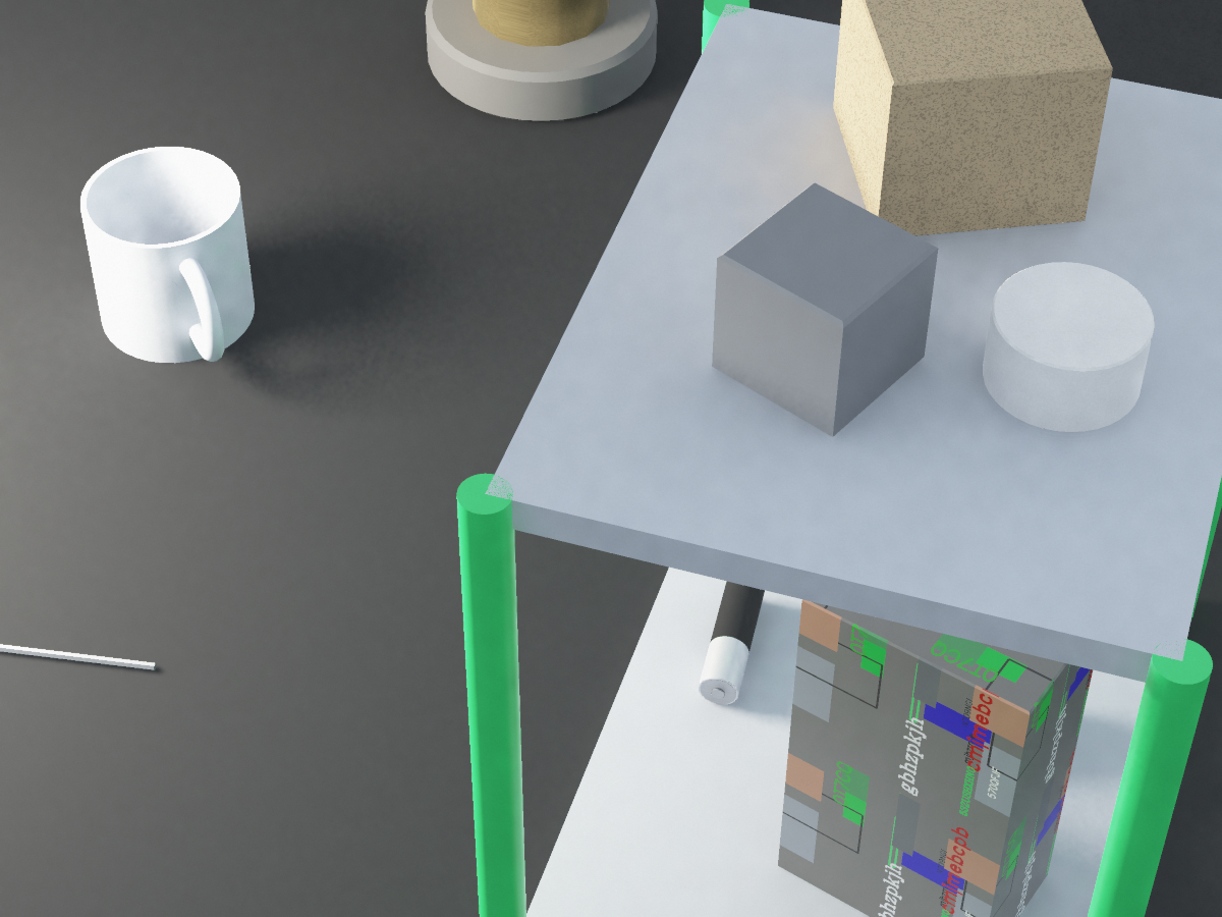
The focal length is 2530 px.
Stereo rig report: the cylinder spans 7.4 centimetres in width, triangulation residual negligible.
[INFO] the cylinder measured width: 7.4 centimetres.
